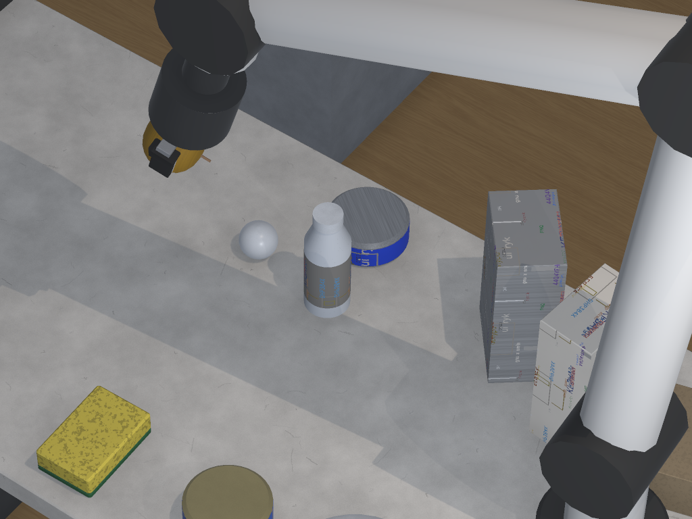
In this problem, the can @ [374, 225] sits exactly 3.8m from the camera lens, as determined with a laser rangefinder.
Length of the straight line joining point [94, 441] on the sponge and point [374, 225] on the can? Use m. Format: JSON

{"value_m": 0.5}

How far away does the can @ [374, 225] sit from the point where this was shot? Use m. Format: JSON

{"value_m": 3.8}

